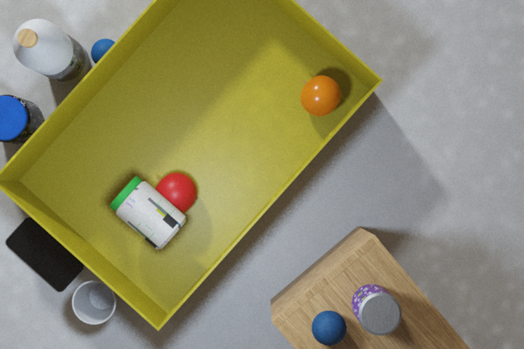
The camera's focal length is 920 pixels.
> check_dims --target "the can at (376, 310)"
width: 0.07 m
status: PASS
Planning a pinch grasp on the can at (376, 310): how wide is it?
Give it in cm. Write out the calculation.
True size: about 7.0 cm (as stated)
There's nothing to calculate: the width is 7.0 cm.
